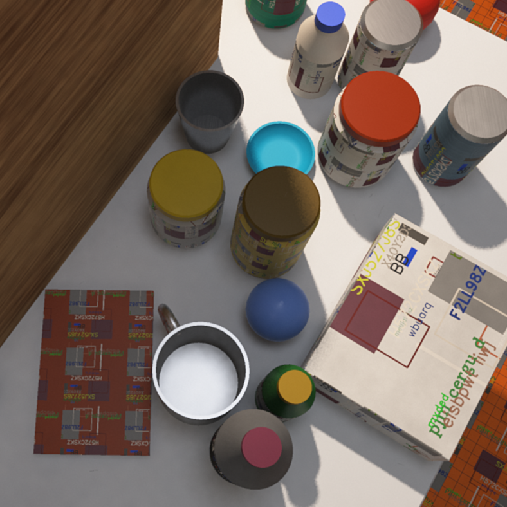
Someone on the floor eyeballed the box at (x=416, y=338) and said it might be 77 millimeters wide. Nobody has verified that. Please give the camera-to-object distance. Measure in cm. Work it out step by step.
Physical size ≈ 16.3 cm
Opposite edges: (341, 297), (489, 381)
Size in the image = √((489 - 341)² + (381 - 297)²) = 170 px
Focal length ≈ 700 px
Depth = focal length × physical size / size in the image = 700 × 16.3 / 170 = 67.1 cm
